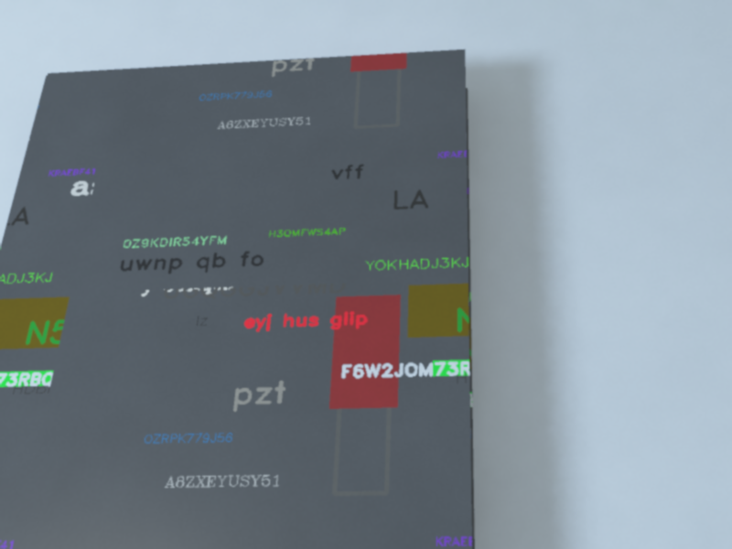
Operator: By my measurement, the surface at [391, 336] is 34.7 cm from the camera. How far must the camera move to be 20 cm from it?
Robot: 14.7 cm.
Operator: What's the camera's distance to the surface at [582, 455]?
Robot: 34.1 cm.
